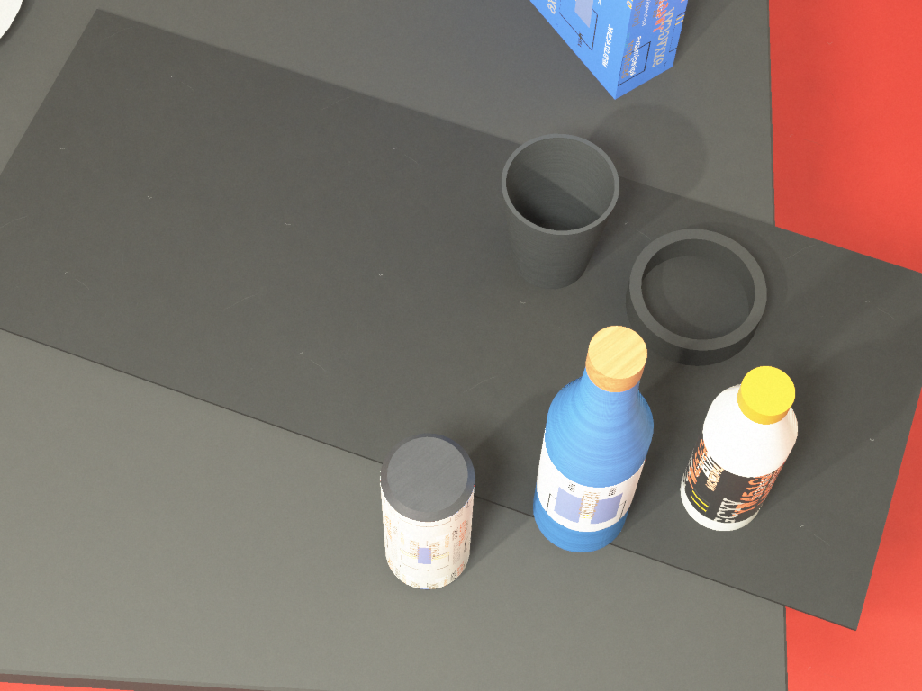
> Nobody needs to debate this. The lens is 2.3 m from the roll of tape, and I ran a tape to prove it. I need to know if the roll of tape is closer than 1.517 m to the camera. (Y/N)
N
